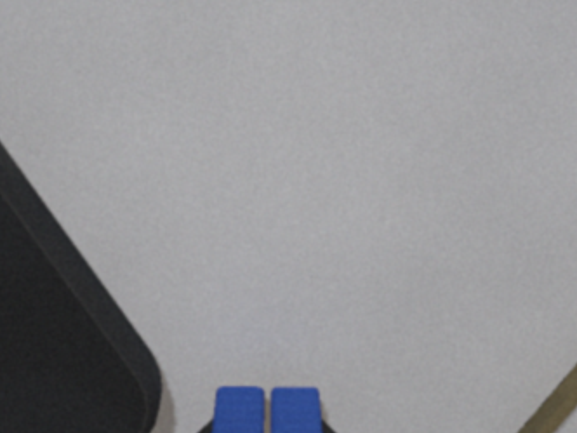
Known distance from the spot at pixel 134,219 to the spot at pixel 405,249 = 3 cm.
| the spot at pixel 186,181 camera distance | 9 cm. |
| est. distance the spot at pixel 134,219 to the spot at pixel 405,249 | 3 cm. |
